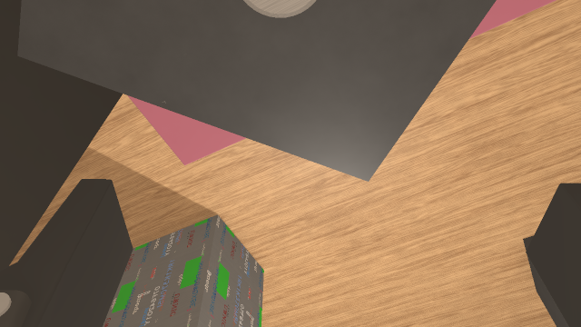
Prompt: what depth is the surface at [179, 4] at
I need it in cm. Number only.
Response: 41.4

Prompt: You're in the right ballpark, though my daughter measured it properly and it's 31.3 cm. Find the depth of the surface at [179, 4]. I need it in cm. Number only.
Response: 31.3

